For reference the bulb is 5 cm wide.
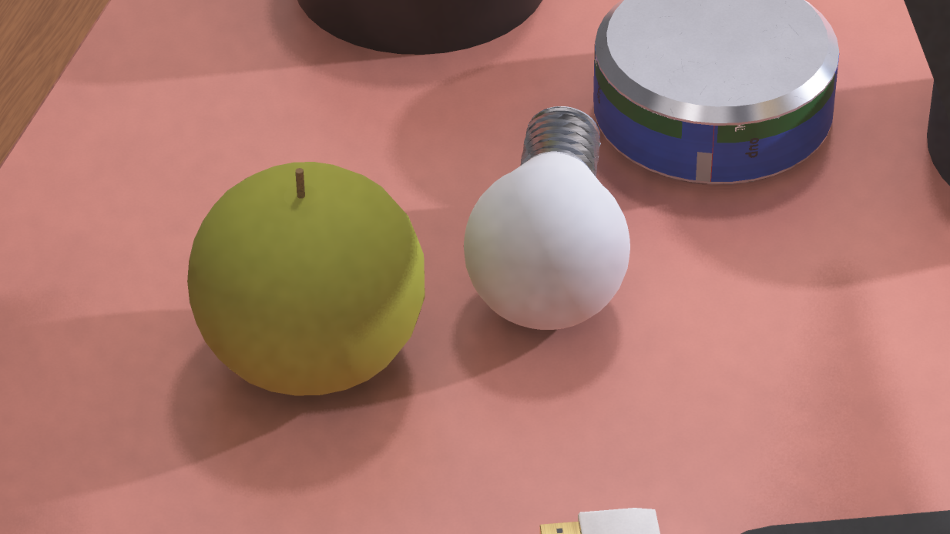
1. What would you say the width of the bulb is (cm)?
5
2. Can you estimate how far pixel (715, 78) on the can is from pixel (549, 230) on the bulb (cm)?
11
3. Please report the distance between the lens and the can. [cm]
93
